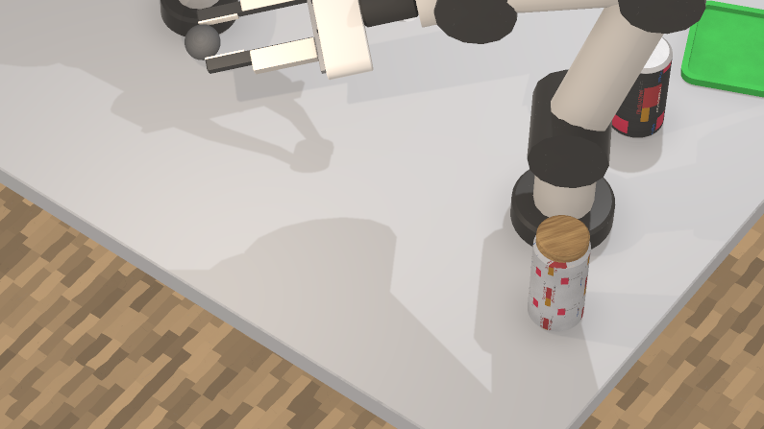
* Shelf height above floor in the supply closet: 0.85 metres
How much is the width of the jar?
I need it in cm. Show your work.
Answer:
Depth ≈ 326.0 cm
Edge pixels: (530, 270), (587, 275)
Size in the image = sqrt((587 - 530)^2 + (275 - 270)^2) = 57 px
Focal length ≈ 3000 px
Real size = depth * size in the image / focal length = 326.0 * 57 / 3000 = 6.2 cm
